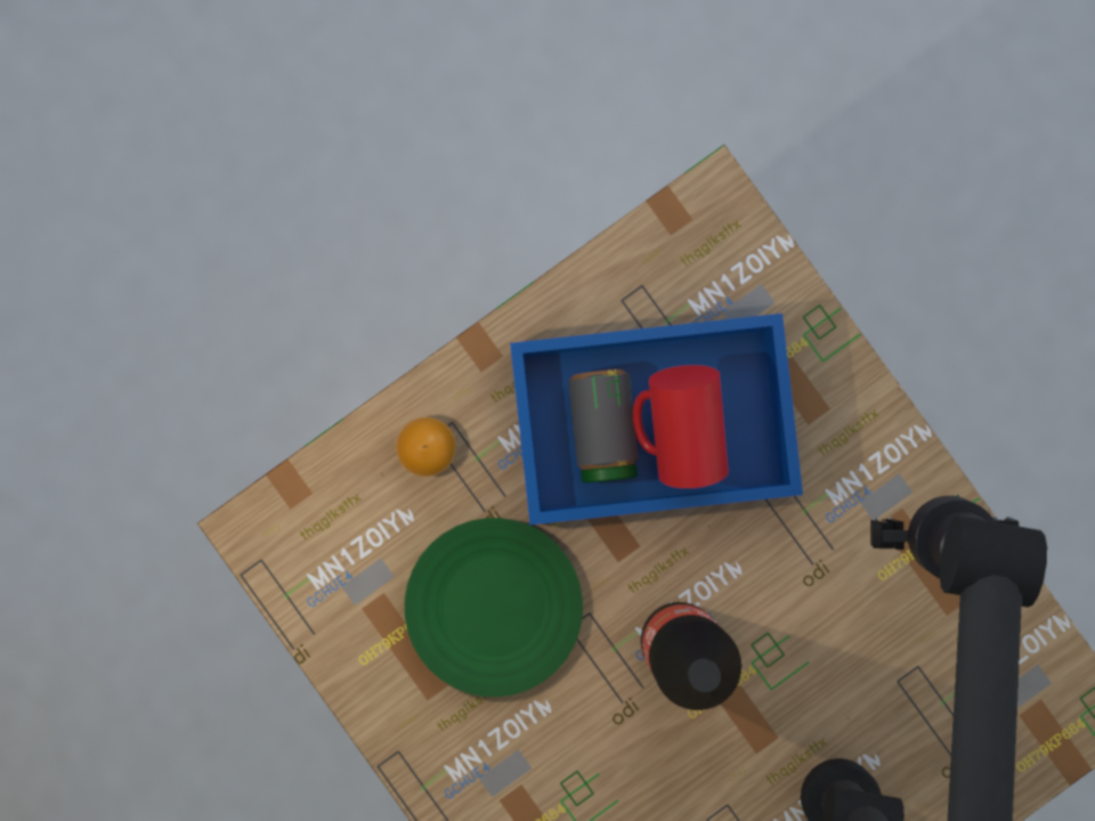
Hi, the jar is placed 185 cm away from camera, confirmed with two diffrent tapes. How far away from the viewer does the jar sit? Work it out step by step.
Depth = 185.0 cm (your figure)
No estimate is needed, so the answer is 185.0 cm.
